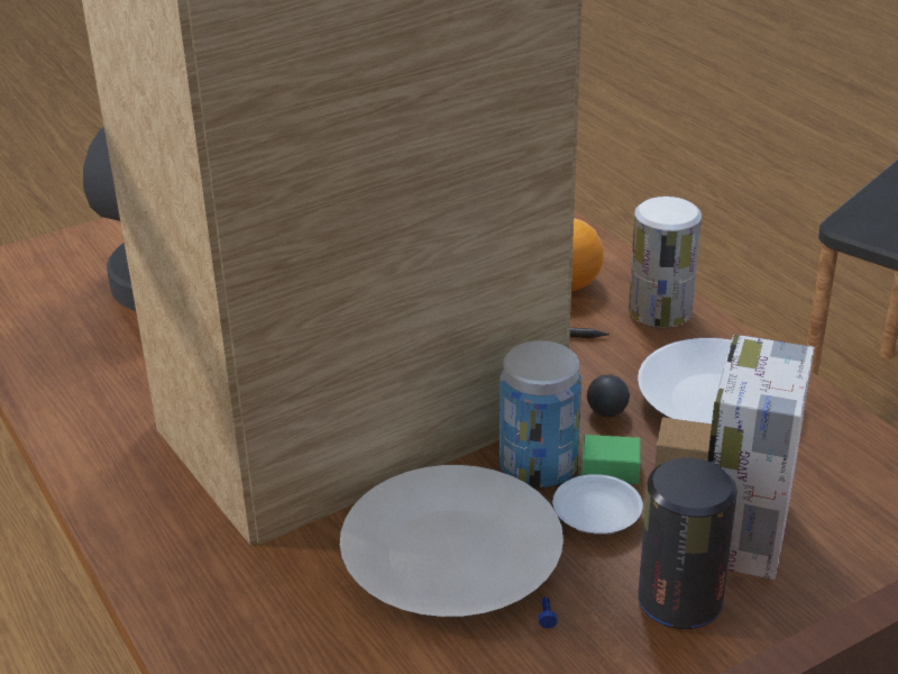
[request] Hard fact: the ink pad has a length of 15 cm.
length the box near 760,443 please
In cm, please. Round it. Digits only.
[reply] 19
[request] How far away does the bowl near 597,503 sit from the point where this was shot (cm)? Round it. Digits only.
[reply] 116
